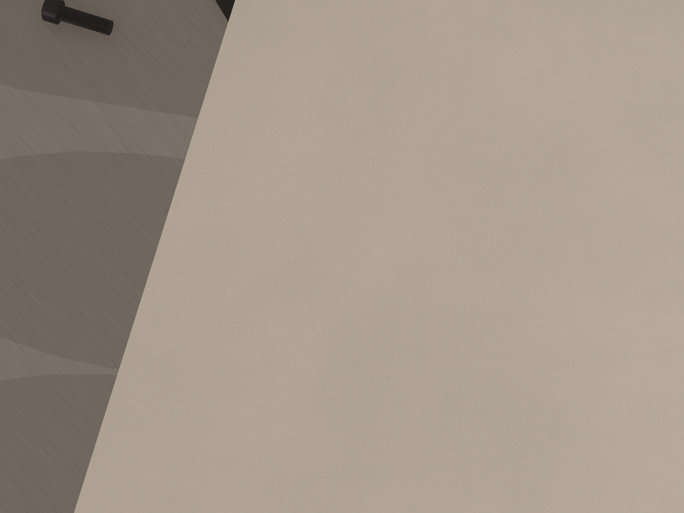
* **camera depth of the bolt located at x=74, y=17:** 418 mm.
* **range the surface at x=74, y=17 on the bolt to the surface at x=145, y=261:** 94 mm.
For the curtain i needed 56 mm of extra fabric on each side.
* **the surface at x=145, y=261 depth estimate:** 420 mm.
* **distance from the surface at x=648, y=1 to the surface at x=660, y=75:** 17 mm.
